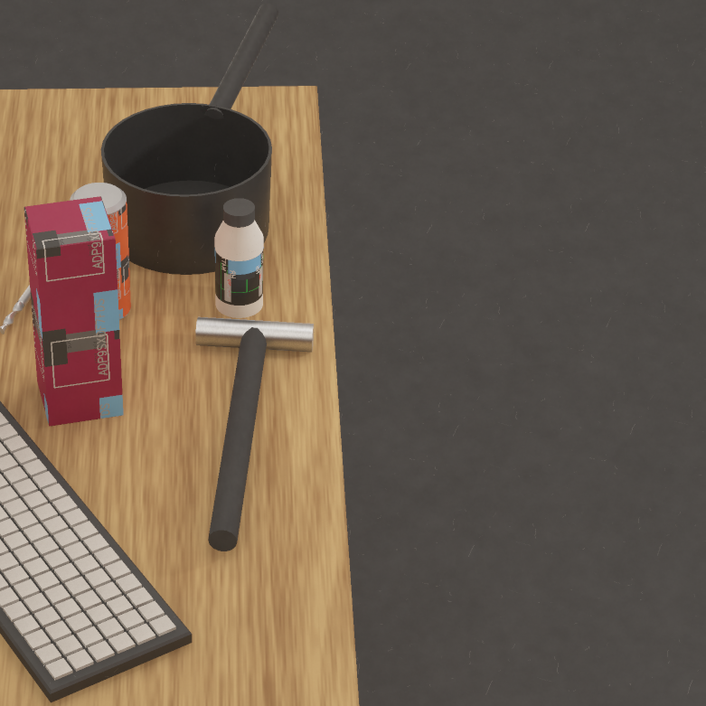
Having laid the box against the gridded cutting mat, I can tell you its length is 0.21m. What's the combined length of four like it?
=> 0.84m
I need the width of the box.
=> 0.08m
